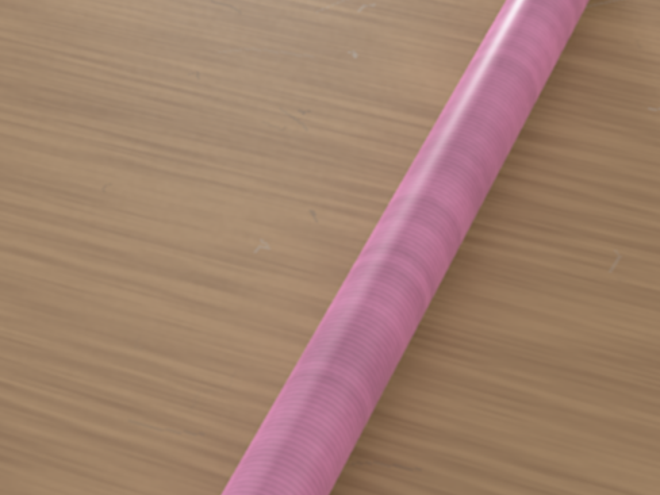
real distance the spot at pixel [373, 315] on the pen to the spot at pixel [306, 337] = 1.2 cm
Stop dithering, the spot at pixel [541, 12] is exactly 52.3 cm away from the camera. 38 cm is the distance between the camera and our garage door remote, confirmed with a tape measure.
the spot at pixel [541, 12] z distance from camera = 52.3 cm
